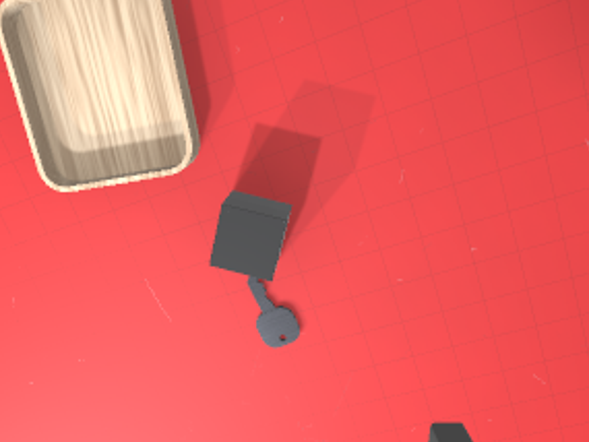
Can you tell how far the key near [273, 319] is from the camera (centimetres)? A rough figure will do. 32 centimetres
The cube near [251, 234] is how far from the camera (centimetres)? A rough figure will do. 28 centimetres
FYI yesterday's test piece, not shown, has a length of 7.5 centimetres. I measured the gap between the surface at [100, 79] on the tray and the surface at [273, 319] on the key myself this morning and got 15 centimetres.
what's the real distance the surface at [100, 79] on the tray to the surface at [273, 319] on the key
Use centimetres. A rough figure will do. 15 centimetres
